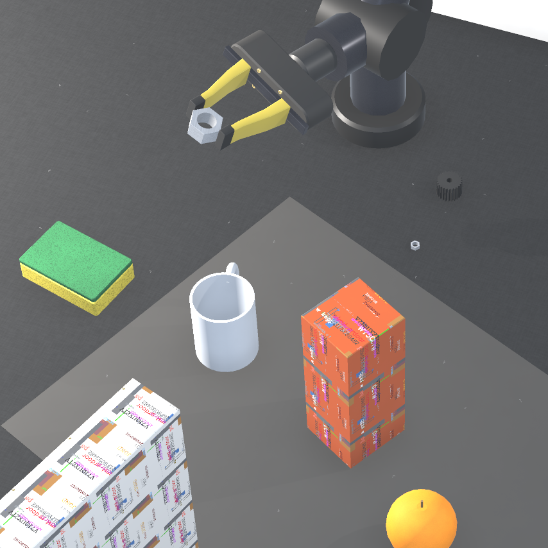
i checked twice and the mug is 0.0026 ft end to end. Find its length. 0.0026 ft can't be right. It looks like about 0.3 ft.
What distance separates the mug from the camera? 7 ft
